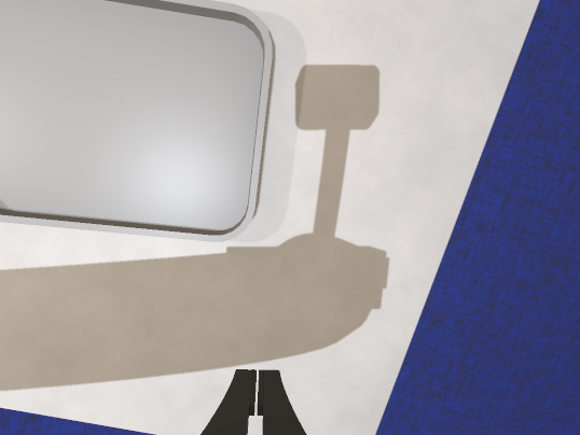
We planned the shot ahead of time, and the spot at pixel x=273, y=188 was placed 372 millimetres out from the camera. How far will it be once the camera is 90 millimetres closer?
282 millimetres
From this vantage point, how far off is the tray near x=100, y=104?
around 332 millimetres
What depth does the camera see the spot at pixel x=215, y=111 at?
around 348 millimetres
